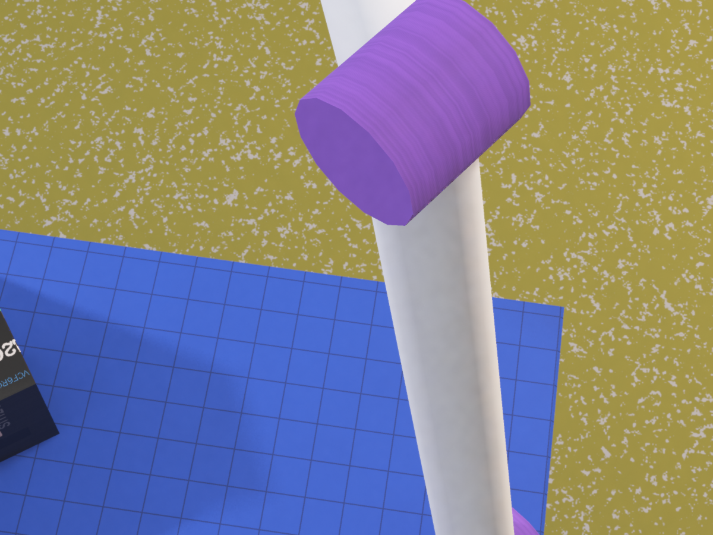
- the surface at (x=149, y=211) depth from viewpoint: 187 centimeters.
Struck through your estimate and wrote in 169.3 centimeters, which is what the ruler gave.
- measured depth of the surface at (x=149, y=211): 169.3 centimeters.
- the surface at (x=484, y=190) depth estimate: 171.3 centimeters.
